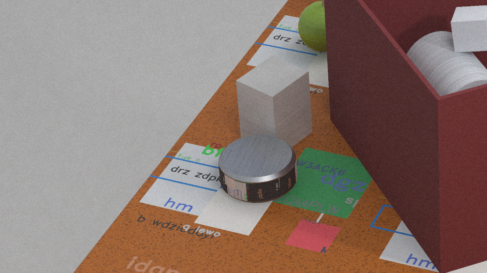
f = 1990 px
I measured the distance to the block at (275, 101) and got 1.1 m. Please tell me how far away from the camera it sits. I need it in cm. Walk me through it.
Depth = 110.0 cm (your figure)
No estimate is needed, so the answer is 110.0 cm.
